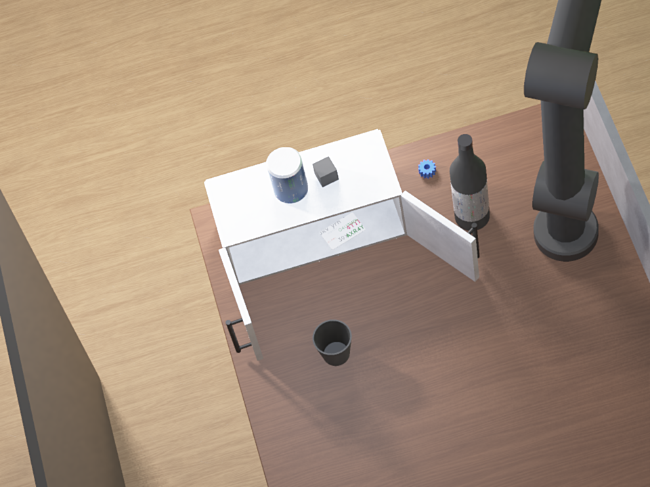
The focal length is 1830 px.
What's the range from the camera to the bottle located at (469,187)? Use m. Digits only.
3.75
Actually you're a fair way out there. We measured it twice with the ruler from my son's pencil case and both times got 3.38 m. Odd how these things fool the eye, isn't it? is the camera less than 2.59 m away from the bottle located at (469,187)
no
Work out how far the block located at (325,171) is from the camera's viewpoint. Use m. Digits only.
3.41
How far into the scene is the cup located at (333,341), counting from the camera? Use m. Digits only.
3.43
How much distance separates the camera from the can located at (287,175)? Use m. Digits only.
3.34
